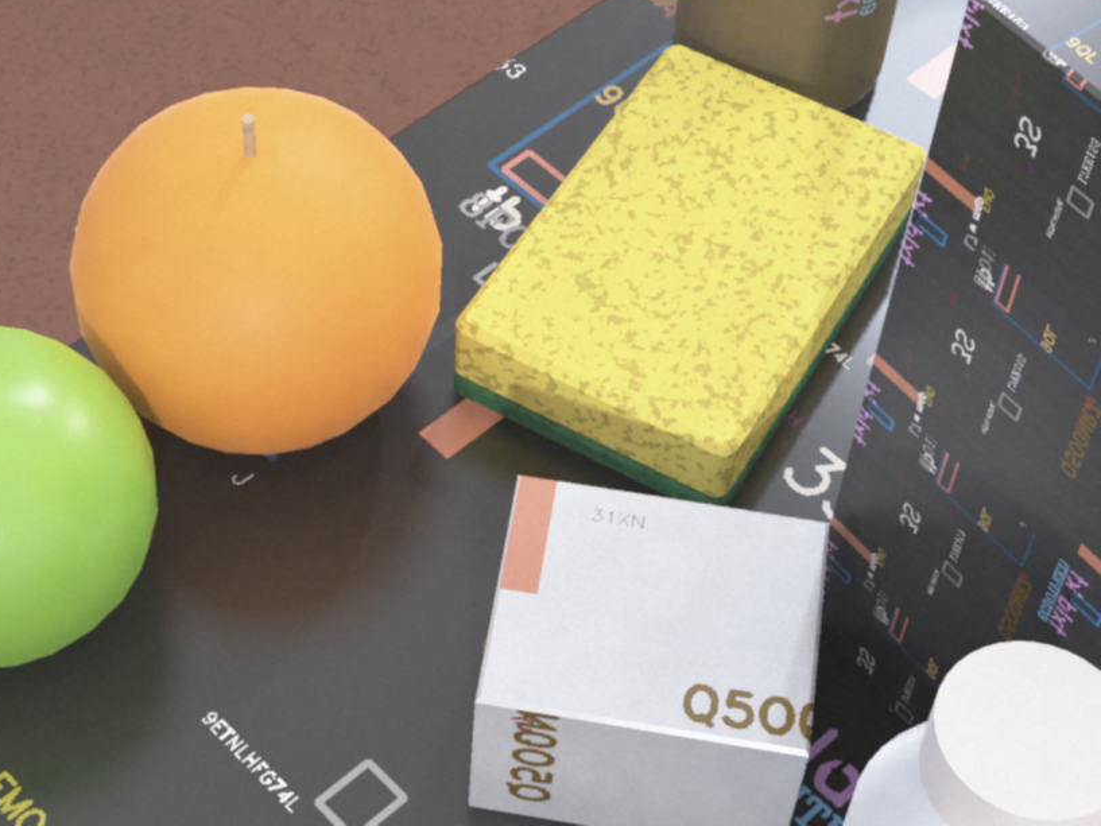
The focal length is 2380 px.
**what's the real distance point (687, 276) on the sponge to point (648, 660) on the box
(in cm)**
11.1

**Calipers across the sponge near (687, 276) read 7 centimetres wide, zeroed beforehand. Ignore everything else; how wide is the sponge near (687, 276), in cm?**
7

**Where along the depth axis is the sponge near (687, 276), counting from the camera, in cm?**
52.3

